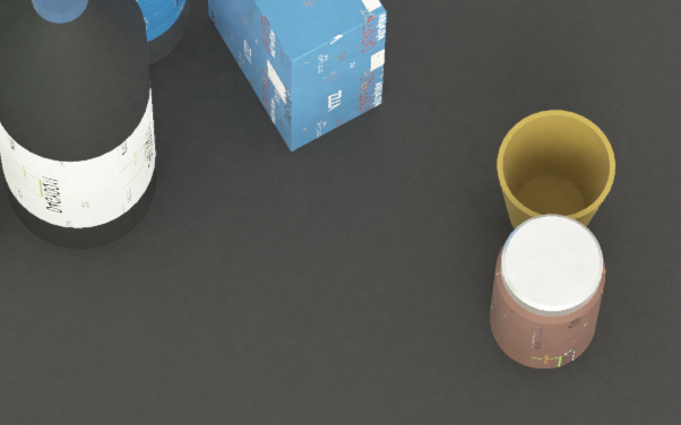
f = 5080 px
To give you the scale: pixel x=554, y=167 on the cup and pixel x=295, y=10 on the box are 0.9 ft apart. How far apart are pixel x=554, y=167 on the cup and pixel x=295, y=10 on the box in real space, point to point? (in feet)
0.9 ft.
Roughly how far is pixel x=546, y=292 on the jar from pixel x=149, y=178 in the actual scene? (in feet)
1.1 ft.
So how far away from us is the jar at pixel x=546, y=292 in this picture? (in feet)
12.1 ft.
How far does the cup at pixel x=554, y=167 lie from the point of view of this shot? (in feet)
12.7 ft.
